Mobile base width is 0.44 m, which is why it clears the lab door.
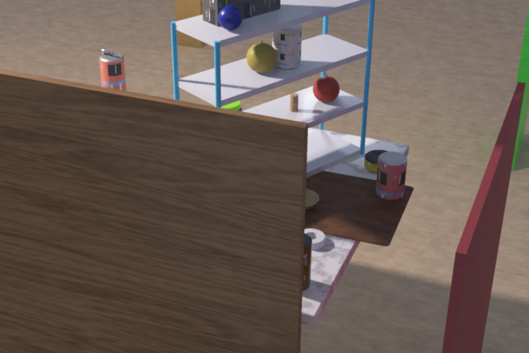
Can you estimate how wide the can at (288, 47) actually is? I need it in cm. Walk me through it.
Distance from the camera ~ 222.4 cm
Edge pixels: (272, 46), (301, 46)
Span in pixels = 301 - 272 = 29 px
Focal length ~ 880 px
Physical span = distance from the camera * span in pixels / focal length = 222.4 * 29 / 880 = 7.3 cm
